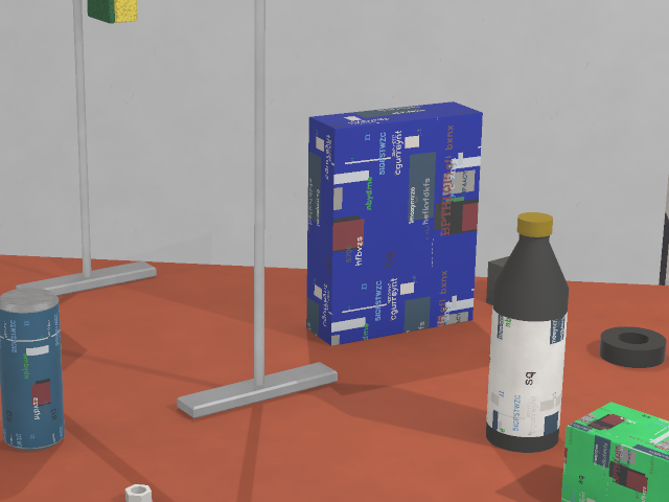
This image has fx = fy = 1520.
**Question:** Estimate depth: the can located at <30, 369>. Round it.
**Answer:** 1.3 m

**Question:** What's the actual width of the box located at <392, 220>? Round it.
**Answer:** 0.2 m

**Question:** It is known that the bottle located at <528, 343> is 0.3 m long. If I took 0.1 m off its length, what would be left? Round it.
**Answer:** 0.2 m

